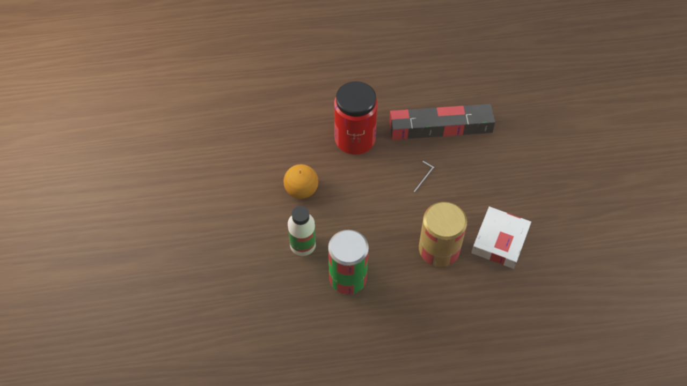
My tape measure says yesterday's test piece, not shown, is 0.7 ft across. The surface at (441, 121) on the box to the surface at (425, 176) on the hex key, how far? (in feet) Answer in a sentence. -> My estimate is 0.4 ft.
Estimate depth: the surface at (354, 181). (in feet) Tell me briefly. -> Somewhere near 5.3 ft.
